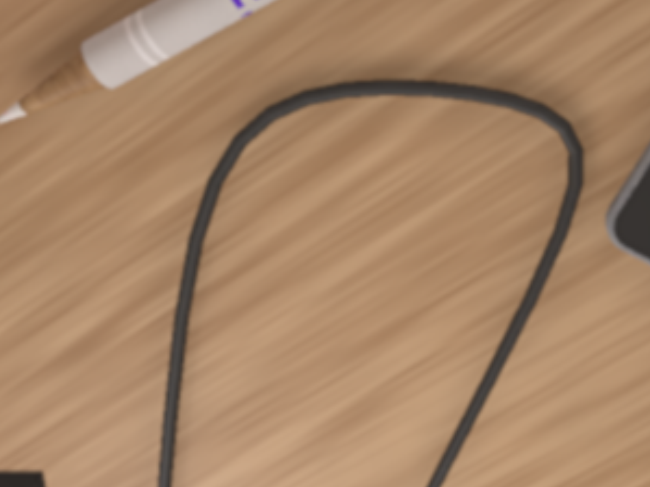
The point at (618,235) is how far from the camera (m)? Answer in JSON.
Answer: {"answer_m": 0.326}
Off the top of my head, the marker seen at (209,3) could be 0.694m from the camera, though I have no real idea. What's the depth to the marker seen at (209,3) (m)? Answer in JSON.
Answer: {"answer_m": 0.308}
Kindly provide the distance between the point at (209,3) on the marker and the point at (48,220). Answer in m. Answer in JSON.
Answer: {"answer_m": 0.101}
